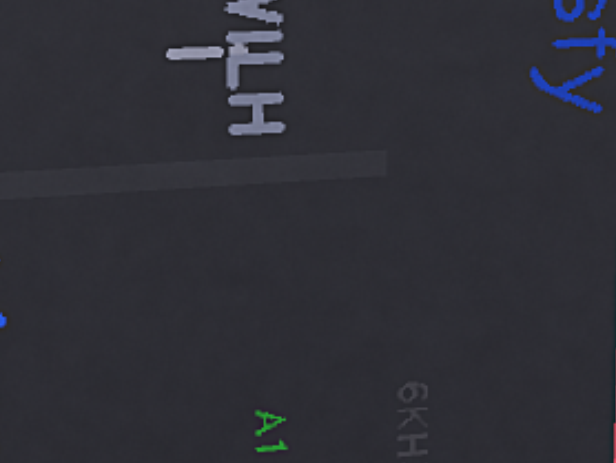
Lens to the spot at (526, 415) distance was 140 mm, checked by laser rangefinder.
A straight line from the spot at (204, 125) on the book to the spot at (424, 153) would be 25 mm long.
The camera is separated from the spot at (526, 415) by 140 mm.
